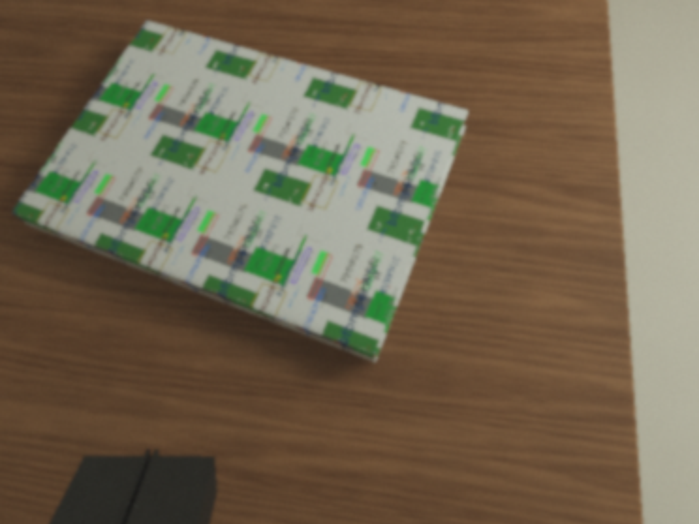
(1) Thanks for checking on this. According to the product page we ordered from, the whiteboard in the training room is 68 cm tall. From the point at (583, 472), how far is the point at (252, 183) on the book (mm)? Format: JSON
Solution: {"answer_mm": 243}
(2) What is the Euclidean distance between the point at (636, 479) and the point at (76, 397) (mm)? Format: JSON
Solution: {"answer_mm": 303}
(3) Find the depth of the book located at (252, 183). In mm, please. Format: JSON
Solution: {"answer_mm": 375}
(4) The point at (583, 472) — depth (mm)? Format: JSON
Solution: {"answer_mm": 321}
